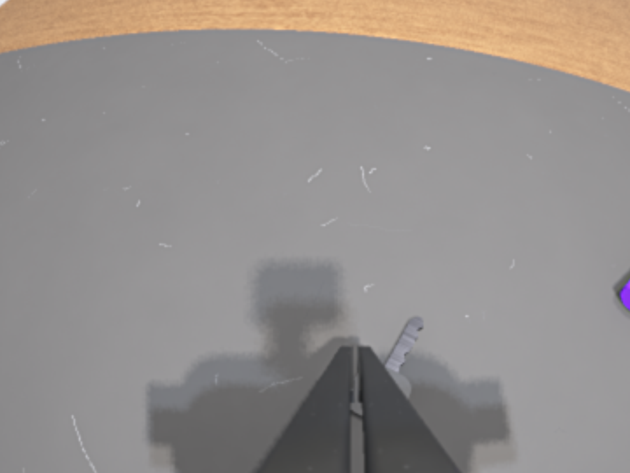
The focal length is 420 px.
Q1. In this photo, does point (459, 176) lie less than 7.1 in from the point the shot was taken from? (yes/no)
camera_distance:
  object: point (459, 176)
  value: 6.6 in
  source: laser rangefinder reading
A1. yes

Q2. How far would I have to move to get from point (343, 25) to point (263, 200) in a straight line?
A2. 71.9 in

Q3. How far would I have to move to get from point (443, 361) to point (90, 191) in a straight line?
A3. 6.5 in

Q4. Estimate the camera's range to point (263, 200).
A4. 6.5 in

